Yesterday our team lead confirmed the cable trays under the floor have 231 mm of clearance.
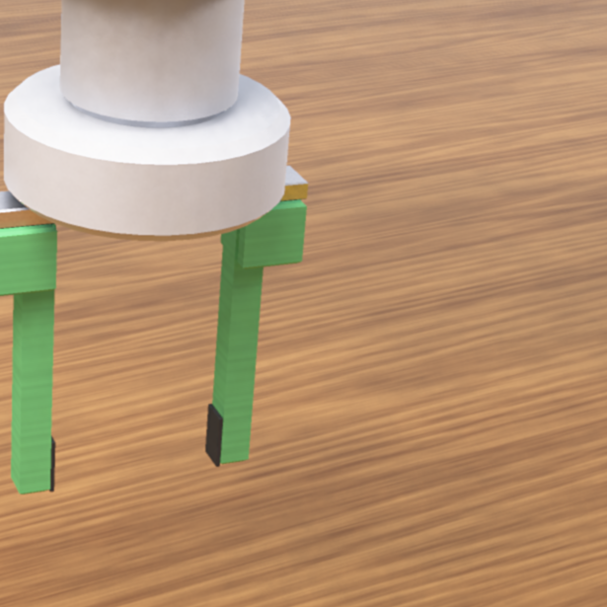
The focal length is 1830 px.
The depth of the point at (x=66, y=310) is 980 mm.
